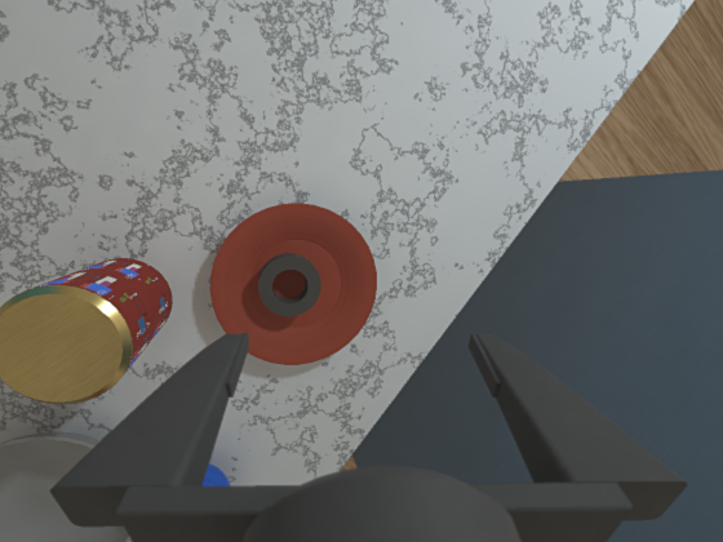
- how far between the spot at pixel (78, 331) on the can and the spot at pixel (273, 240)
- 16 cm
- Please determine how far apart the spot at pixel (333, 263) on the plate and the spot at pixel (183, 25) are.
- 23 cm
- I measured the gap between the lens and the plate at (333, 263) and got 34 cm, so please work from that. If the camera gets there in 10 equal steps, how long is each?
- 3.4 cm
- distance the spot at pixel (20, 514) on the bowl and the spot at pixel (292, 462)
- 24.5 cm
